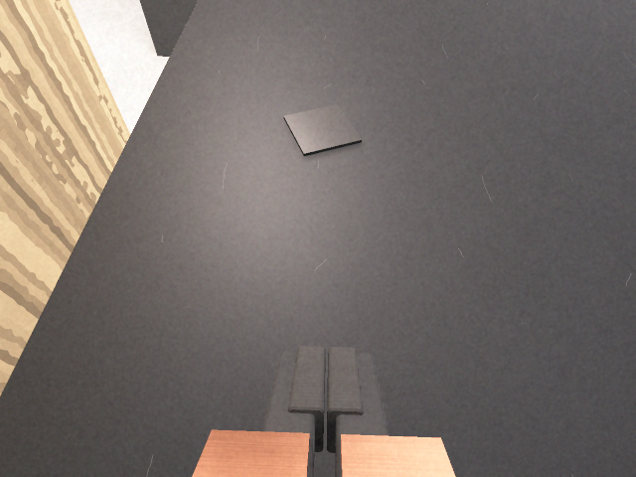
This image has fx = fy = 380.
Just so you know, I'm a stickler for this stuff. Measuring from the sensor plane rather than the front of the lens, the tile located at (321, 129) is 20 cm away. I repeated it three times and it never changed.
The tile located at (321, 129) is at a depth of 20 cm.
